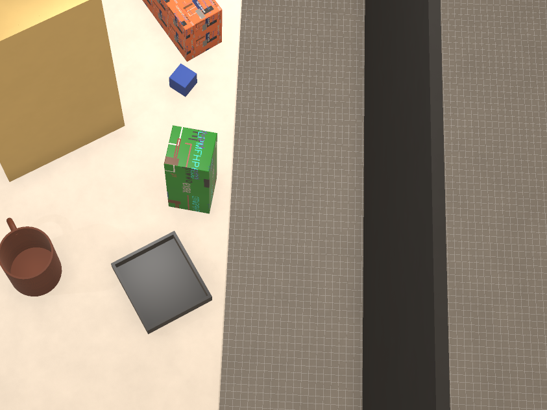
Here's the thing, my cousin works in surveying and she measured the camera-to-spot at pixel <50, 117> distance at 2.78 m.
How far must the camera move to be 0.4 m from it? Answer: 2.38 m
